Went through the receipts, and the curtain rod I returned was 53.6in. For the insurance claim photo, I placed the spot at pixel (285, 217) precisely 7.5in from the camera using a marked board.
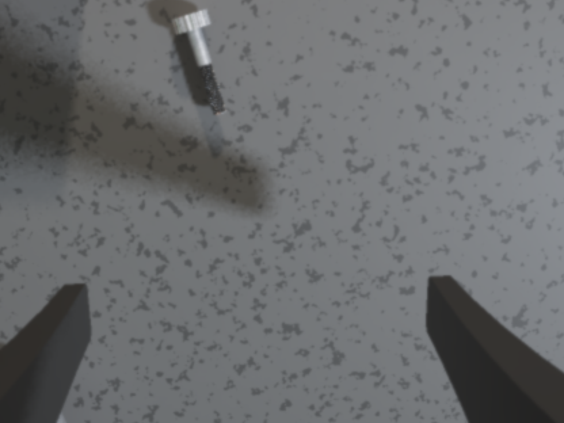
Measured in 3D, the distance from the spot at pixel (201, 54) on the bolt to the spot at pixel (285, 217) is 2.1in.
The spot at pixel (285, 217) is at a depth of 7.5in.
